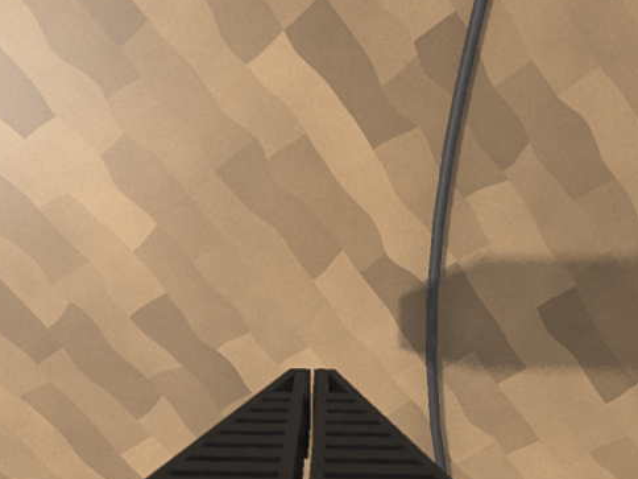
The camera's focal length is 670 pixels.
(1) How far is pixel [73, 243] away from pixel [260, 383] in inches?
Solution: Somewhere around 2.9 inches.
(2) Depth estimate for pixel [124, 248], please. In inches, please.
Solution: That's 8 inches.
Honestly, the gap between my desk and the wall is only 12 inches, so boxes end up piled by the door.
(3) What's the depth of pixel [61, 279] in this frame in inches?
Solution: The depth is 8.2 inches.
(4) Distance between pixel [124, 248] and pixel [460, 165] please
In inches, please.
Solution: Just about 4.1 inches.
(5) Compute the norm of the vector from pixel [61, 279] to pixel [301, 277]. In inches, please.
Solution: Estimated: 2.9 inches.
